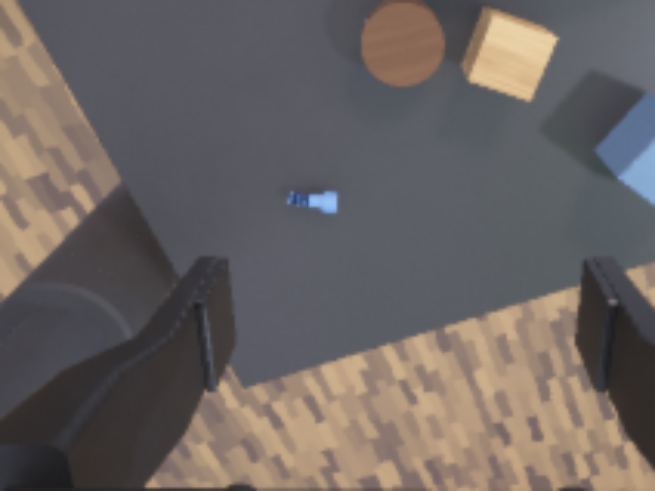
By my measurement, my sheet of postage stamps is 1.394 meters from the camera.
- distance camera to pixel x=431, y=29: 0.314 meters.
